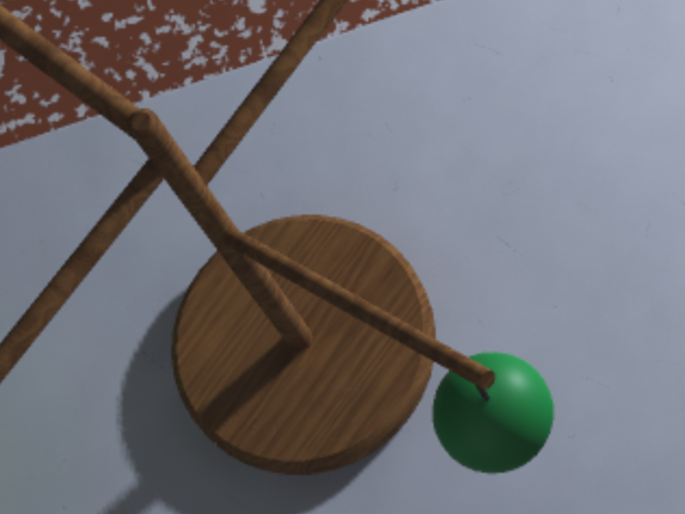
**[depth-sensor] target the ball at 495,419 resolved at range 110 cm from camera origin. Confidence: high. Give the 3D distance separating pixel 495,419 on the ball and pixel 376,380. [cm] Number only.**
18.5

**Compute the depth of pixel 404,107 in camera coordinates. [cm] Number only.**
132.9

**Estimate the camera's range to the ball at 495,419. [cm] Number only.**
110

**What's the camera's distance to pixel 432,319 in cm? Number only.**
129

